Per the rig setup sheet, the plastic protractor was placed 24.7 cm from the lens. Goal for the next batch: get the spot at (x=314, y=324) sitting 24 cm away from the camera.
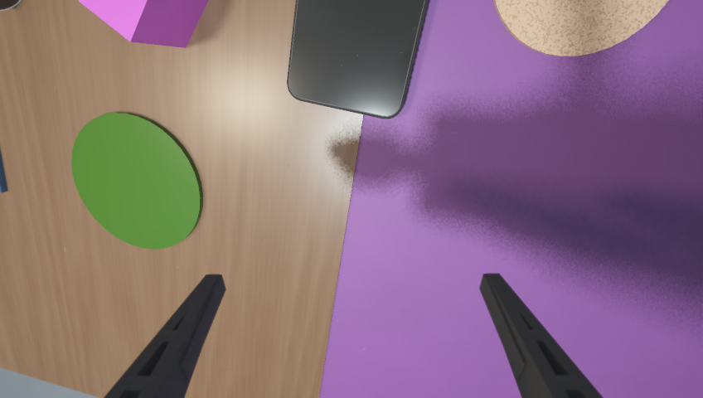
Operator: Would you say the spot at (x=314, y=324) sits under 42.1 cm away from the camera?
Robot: yes
